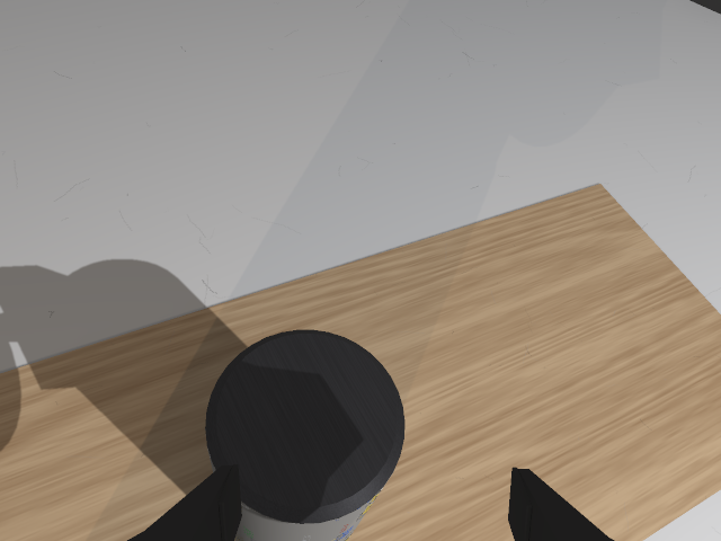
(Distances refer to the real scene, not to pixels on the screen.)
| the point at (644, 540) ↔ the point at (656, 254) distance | 21.6 centimetres |
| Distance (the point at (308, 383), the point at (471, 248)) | 22.8 centimetres |
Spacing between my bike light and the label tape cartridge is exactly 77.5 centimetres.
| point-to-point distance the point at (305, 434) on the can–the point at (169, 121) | 32.5 centimetres |
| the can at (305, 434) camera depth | 20.2 centimetres |
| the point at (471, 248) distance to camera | 41 centimetres |
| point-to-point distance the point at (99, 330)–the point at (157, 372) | 4.5 centimetres |
